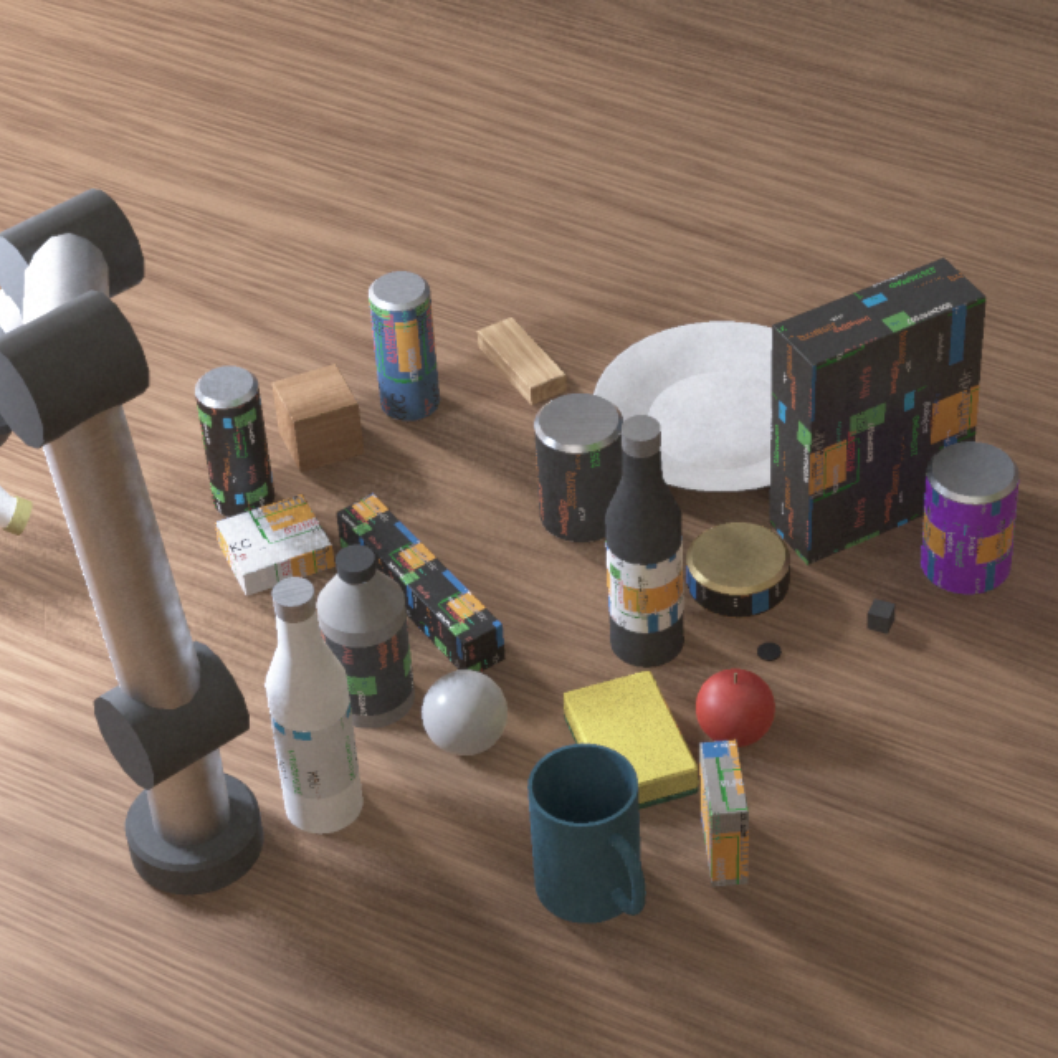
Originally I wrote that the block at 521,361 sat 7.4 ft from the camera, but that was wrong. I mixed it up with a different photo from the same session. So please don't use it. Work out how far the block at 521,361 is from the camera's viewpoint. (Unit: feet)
8.5 ft
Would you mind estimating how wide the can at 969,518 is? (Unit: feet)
0.2 ft
